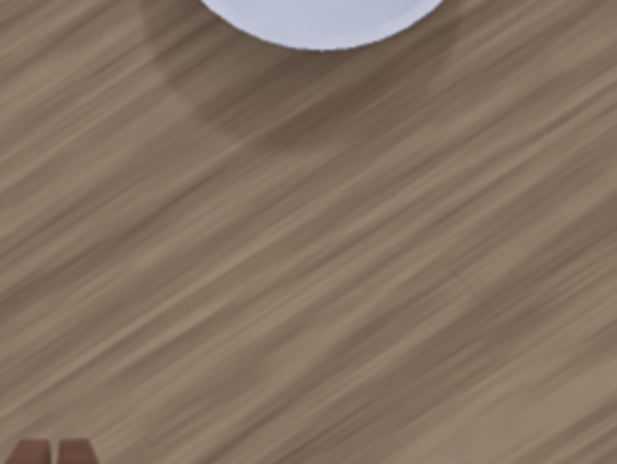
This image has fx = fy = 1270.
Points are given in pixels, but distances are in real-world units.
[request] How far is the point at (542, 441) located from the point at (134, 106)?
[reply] 5.3 inches
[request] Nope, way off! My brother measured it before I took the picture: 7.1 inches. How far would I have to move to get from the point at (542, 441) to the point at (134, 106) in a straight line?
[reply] 7.1 inches
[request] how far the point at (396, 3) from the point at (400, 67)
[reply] 1.1 inches
